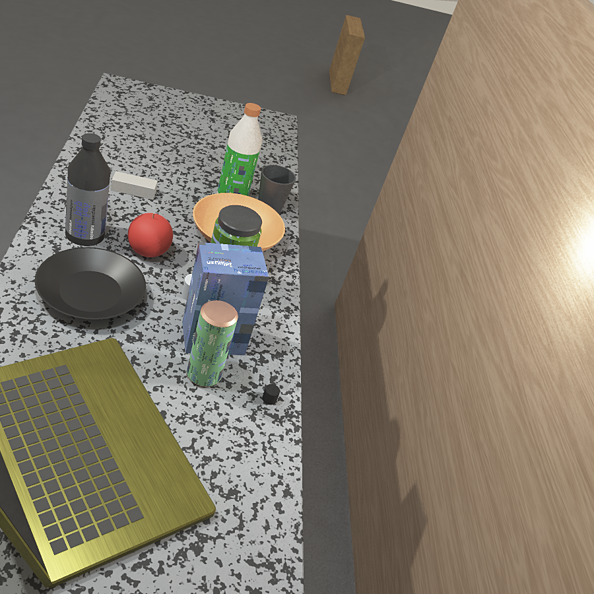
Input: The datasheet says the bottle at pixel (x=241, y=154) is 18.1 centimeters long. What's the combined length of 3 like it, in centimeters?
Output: 54.3 centimeters.
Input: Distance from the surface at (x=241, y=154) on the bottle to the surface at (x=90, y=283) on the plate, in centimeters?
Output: 40.1 centimeters.
